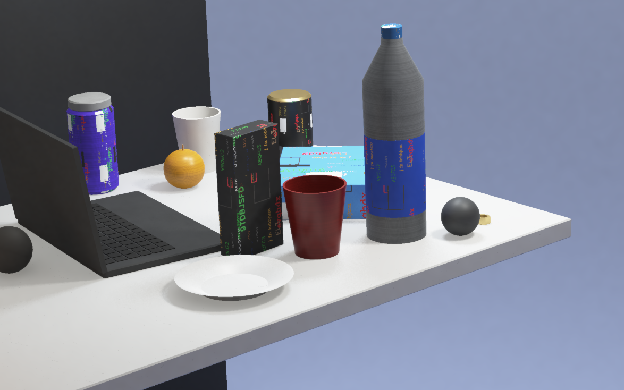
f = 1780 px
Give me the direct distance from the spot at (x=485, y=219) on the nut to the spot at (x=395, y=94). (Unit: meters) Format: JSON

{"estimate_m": 0.26}

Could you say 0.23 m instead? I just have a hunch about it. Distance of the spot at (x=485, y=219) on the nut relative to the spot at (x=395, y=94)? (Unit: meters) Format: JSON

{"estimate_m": 0.26}

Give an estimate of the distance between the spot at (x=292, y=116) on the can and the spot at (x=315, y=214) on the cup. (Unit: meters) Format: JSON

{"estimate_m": 0.49}

